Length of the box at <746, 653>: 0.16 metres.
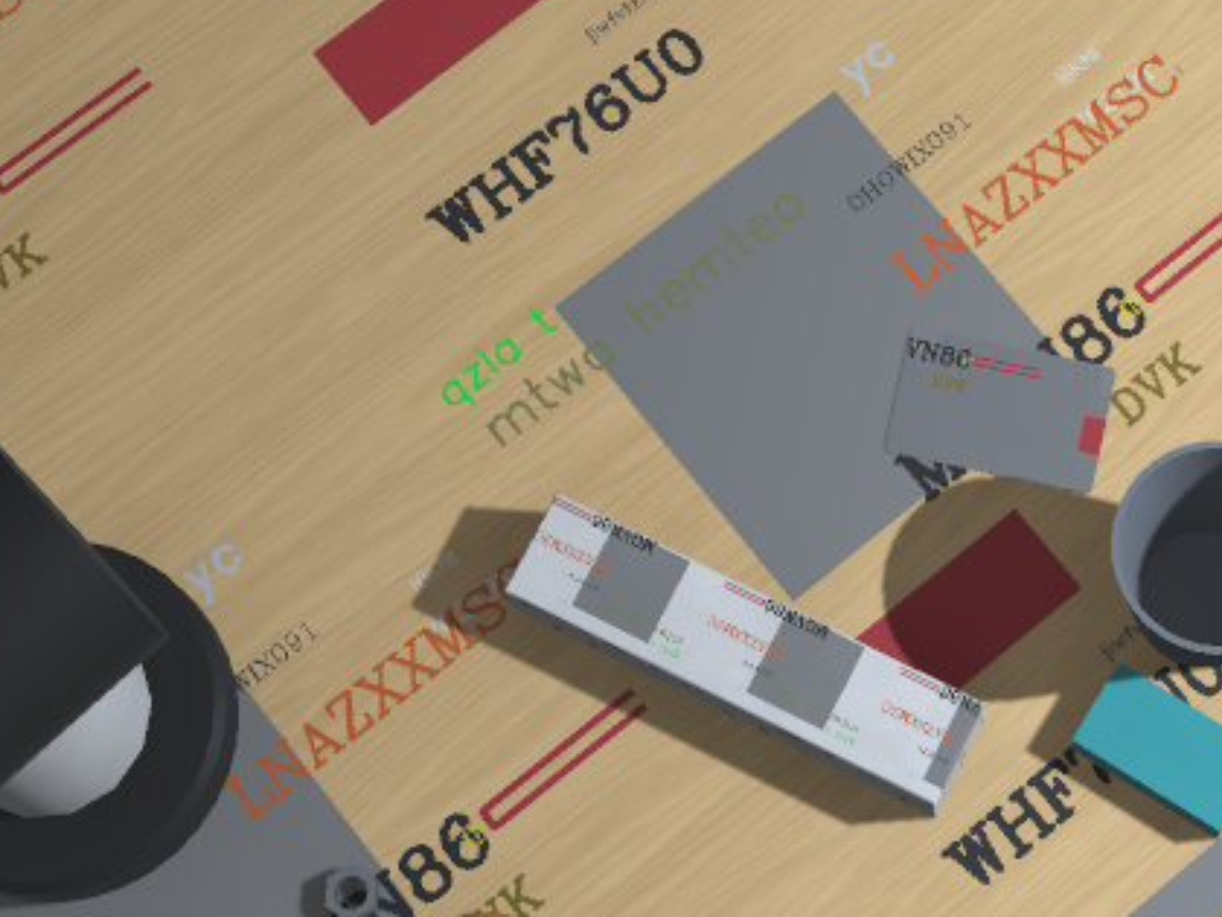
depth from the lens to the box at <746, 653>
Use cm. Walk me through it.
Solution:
True span = 16.0 cm, as given
Edge pixels: (529, 547), (961, 761)
Span in pixels = sqrt((961 - 529)^2 + (761 - 547)^2) = 482 px
Focal length ≈ 3770 px
Distance from the camera = focal length * true span / span in pixels = 3770 * 16.0 / 482 = 125.1 cm
